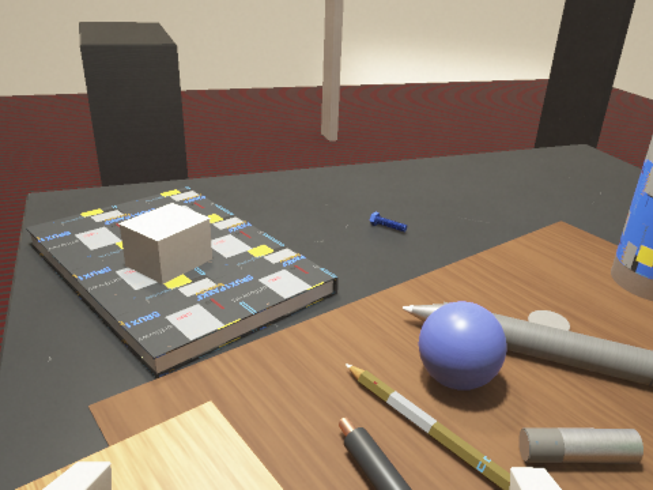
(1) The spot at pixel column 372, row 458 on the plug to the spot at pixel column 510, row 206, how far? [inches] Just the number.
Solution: 12.5
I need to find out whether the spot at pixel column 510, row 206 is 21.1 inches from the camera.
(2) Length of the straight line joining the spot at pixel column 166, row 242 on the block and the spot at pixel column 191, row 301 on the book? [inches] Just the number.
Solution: 1.4
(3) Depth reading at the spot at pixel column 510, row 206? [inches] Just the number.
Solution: 19.3
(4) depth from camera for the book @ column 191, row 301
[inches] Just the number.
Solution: 12.8
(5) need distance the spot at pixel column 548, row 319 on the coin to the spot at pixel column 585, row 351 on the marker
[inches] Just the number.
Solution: 1.9
